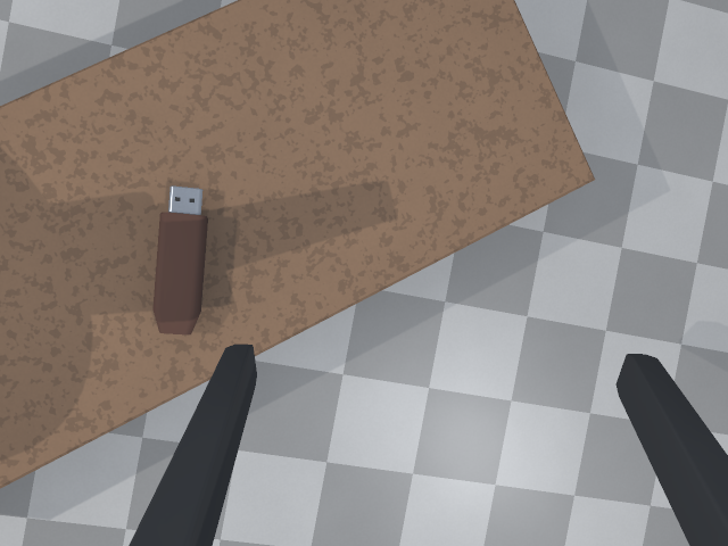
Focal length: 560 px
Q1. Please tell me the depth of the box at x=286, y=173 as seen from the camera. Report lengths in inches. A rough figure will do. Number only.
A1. 6

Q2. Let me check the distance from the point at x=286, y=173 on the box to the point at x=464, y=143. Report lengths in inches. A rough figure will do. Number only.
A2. 2

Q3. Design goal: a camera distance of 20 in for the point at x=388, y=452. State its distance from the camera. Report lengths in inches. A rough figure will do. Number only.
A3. 7

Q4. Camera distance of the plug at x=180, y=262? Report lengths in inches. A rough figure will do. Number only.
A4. 6

